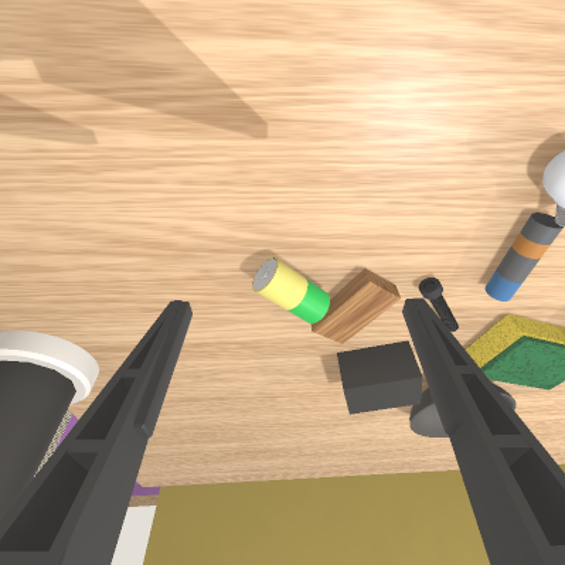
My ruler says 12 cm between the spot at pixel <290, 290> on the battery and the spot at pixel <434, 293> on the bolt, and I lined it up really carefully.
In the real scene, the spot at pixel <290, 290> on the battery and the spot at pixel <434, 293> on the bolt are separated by 12 cm, point to point.
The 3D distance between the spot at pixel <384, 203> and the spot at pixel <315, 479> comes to 76 cm.
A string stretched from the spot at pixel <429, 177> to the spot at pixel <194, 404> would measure 37 cm.
